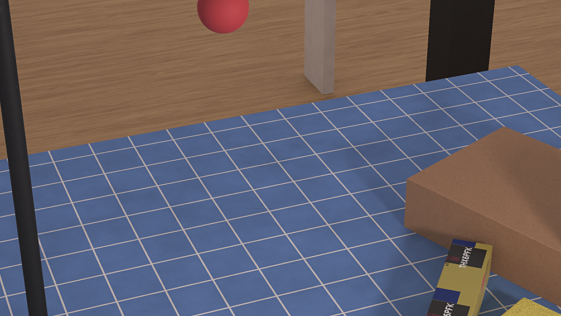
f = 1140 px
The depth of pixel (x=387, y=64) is 360.4 cm.
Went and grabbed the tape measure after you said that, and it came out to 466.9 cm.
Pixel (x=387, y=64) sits 466.9 cm from the camera.
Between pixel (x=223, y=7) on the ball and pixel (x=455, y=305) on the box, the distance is 51.3 cm.
